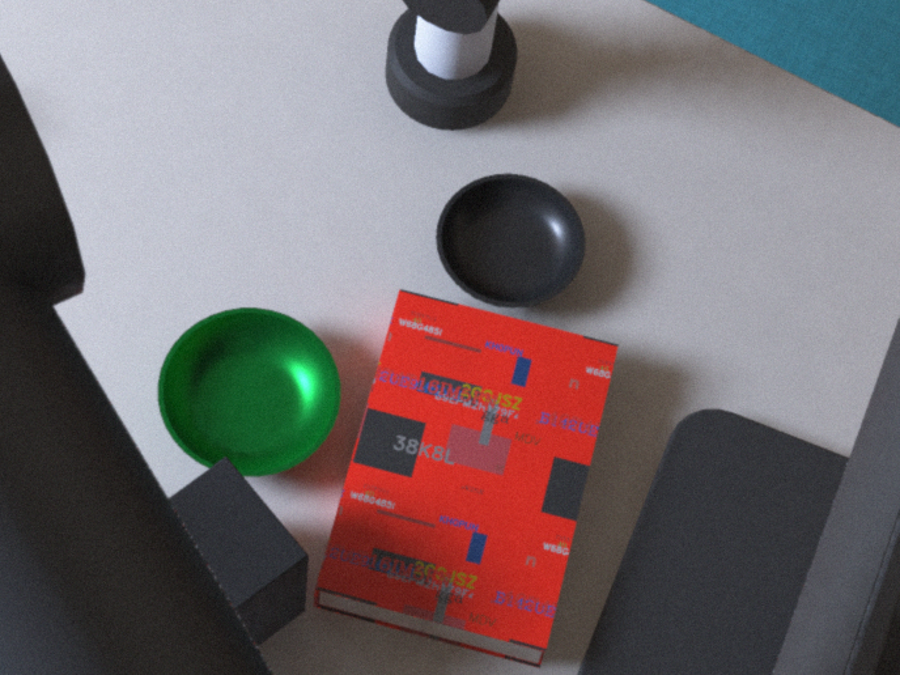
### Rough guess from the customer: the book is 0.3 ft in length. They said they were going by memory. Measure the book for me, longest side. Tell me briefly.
The span of the book along its longest direction is 0.6 ft.

